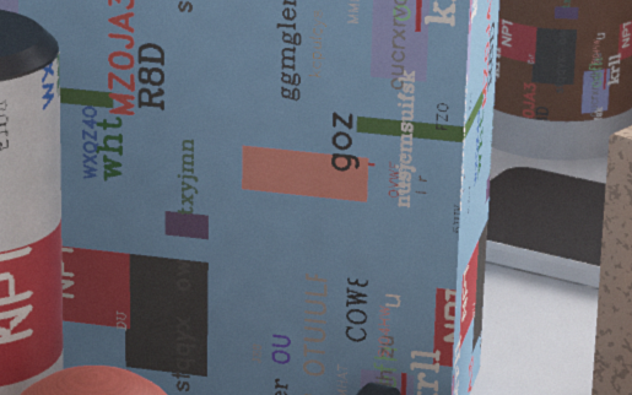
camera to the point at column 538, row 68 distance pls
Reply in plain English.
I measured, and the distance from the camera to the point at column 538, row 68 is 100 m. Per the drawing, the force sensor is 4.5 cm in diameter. It looks closer to 101.6 cm, so I'd double-check that 100 m.
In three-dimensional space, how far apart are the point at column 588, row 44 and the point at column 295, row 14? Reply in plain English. The distance is about 25.9 cm.
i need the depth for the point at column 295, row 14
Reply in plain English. 77.5 cm or so.
